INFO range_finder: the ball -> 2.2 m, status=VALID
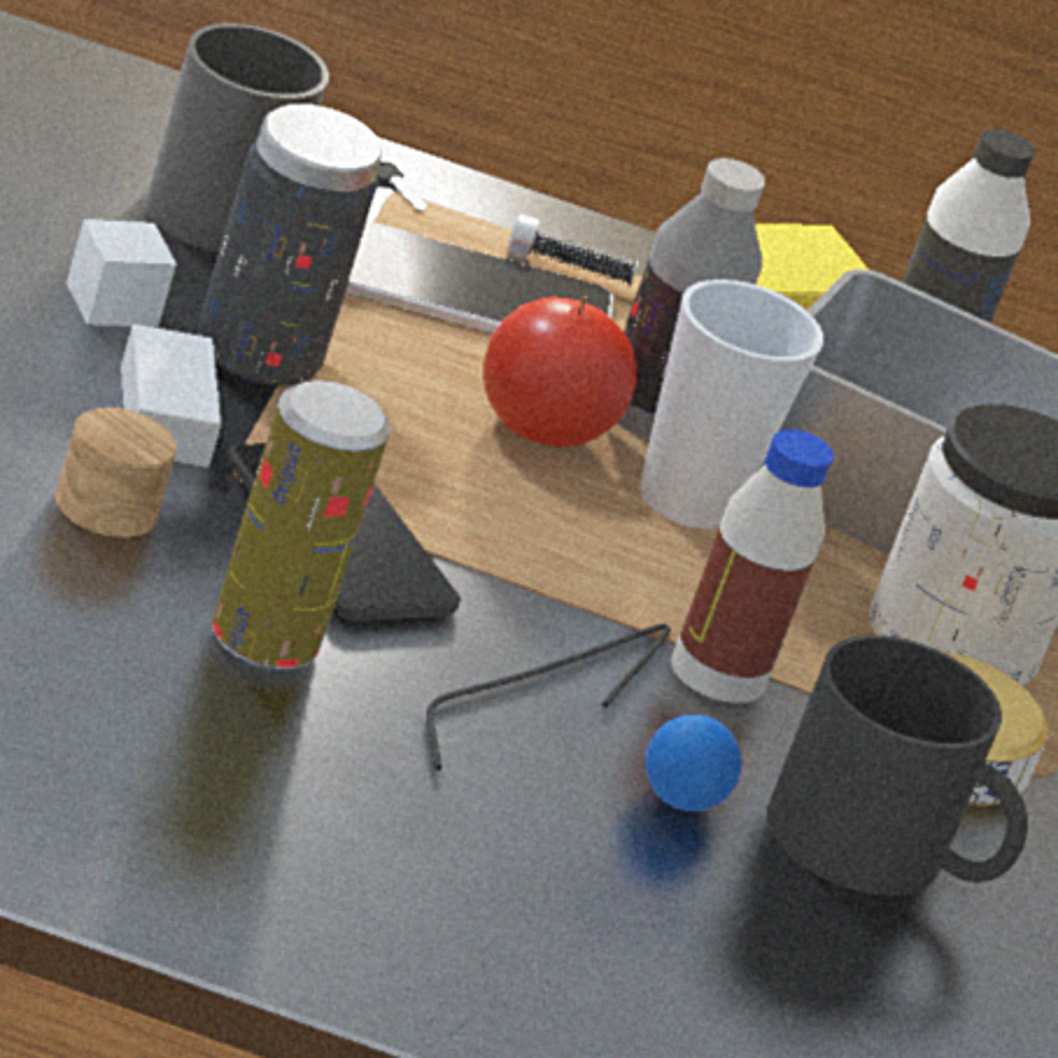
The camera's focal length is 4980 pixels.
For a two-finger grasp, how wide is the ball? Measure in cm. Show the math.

Distance from the camera = 220.0 cm (as stated)
Edge pixels: (646, 763), (739, 763)
Size in the image = 739 - 646 = 93 px
True size = distance from the camera × size in the image / focal length = 220.0 × 93 / 4980 = 4.1 cm
